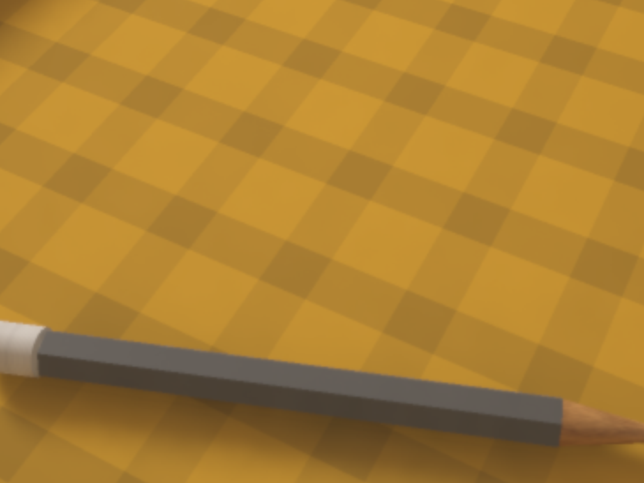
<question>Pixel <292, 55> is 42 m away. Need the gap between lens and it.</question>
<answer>42 m can't be right. It looks like about 0.224 m.</answer>
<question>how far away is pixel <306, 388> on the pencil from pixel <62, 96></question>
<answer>Around 0.101 m, point to point.</answer>
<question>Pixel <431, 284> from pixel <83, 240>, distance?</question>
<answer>Just about 0.071 m.</answer>
